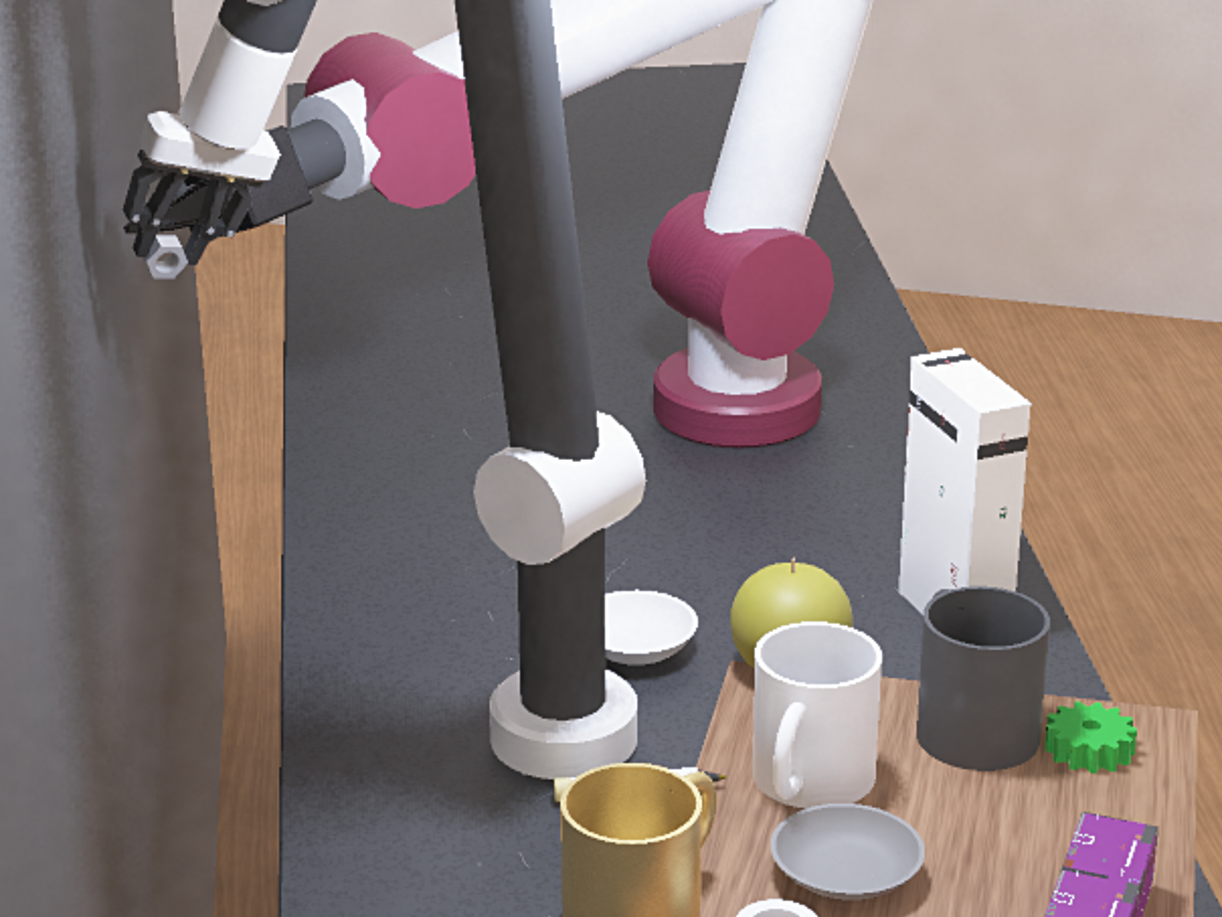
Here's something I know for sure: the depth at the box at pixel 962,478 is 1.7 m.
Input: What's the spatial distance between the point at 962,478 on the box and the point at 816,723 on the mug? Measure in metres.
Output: 0.23 m
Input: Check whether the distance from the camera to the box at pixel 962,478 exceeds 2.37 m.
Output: no
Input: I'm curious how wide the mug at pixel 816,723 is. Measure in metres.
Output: 0.07 m
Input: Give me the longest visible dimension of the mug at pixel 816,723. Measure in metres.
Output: 0.11 m
